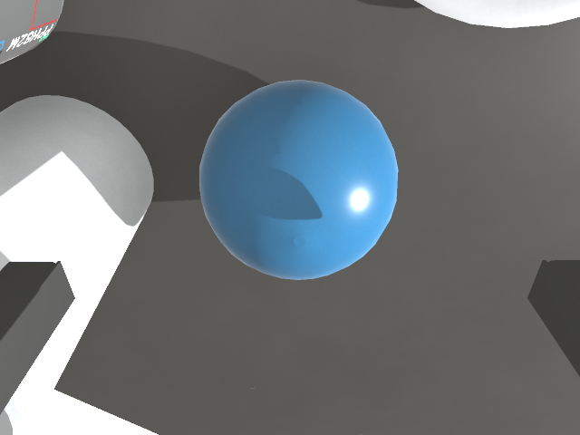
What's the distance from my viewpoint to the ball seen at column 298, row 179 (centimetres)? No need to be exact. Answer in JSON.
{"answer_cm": 11}

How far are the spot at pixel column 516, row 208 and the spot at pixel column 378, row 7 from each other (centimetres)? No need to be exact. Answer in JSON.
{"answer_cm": 11}

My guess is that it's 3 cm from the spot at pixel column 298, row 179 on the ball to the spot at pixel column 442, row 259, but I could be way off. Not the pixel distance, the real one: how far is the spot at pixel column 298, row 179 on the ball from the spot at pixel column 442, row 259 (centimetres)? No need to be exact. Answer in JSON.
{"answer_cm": 13}

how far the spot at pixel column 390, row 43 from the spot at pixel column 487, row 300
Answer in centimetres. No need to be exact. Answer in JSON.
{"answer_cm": 15}

